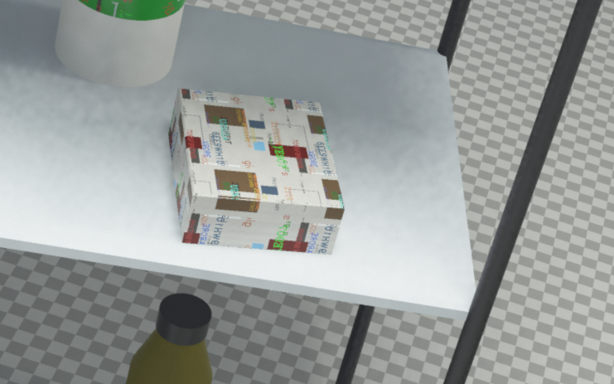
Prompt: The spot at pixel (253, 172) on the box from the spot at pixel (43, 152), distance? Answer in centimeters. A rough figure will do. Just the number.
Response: 10

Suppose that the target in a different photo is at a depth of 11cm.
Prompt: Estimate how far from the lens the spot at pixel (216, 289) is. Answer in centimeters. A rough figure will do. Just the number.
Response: 132

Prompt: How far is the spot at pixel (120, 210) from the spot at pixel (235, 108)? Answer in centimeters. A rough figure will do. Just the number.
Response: 8

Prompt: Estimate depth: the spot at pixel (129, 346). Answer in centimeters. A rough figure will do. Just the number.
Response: 125

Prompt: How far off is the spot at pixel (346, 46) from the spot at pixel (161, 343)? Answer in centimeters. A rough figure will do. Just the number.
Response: 20

